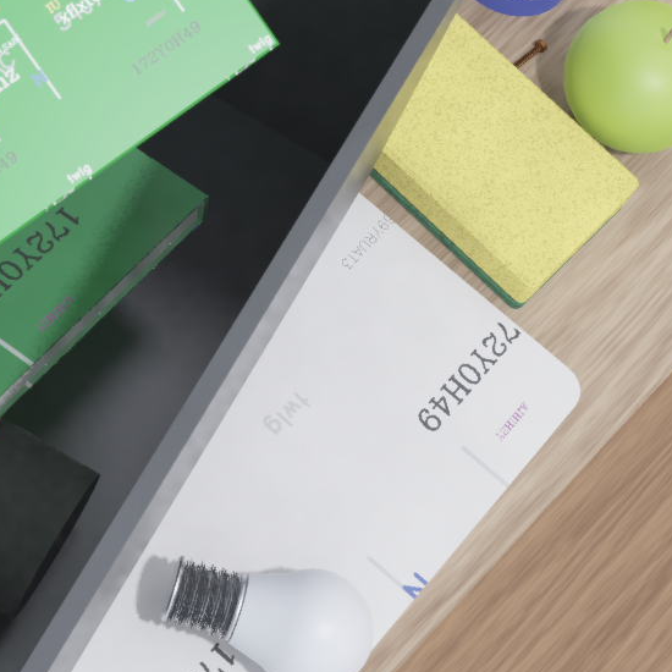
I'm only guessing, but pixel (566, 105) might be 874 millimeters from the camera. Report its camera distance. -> It's 955 millimeters away.
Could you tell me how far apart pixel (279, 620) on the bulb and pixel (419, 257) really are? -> Estimated: 185 millimeters.
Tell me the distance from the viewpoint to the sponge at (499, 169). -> The sponge at (499, 169) sits about 905 millimeters away.
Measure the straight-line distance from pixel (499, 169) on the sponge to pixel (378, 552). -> It comes to 169 millimeters.
